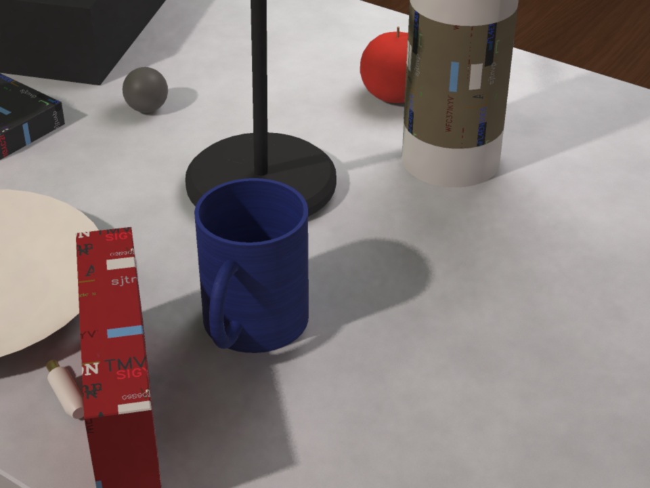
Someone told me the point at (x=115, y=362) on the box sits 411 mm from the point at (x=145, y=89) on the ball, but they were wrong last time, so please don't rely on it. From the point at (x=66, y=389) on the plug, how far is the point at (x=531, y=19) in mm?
approx. 2527 mm

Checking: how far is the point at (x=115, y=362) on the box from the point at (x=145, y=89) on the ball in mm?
approx. 433 mm

